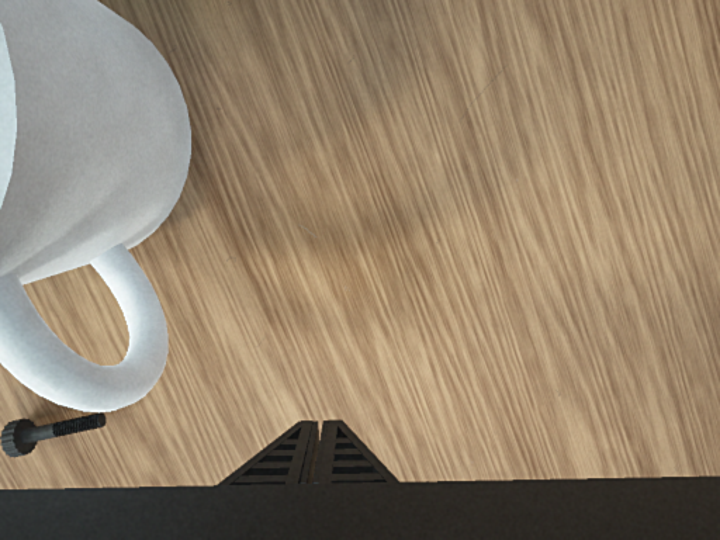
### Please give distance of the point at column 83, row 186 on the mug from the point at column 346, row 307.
Just about 9 cm.

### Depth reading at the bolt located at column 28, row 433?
Around 16.9 cm.

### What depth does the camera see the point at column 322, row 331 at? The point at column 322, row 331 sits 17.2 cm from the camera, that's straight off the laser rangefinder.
17.2 cm, as you mentioned.

